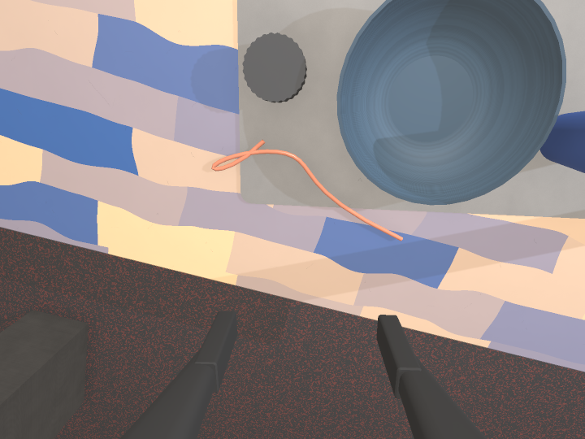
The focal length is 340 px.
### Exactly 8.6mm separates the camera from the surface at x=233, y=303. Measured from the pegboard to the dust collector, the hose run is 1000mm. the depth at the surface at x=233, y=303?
I think there's been a mix-up: it looks like 1121mm, not 8.6mm.

